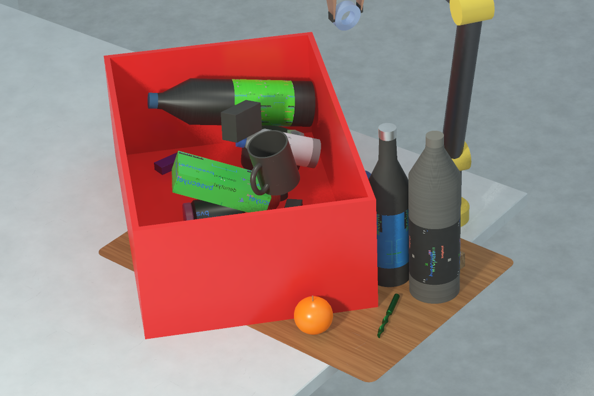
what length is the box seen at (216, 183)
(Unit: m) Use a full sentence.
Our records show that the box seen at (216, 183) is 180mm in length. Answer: The true length of the box seen at (216, 183), not its pixel size, is 0.18 meters.
